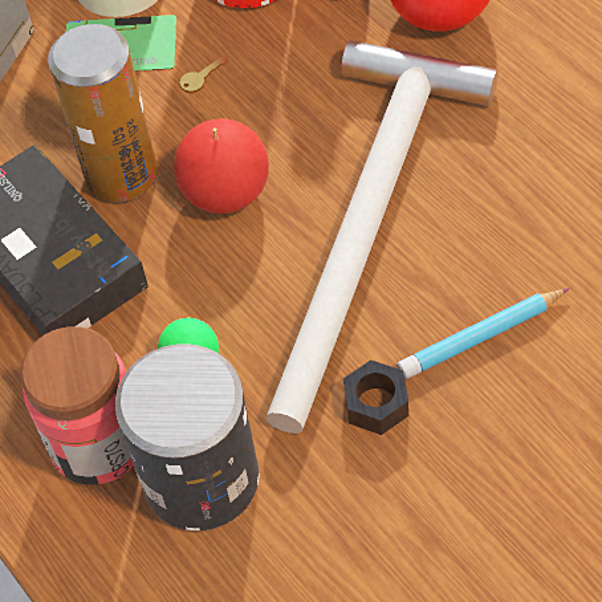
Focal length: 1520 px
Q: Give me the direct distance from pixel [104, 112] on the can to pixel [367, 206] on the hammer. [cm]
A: ~18.8 centimeters
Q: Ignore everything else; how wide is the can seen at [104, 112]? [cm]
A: ~5 centimeters
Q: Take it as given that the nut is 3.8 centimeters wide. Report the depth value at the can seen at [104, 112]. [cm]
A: ~100.7 centimeters
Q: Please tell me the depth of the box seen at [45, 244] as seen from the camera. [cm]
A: ~104.2 centimeters
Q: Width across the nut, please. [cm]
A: 3.8 centimeters
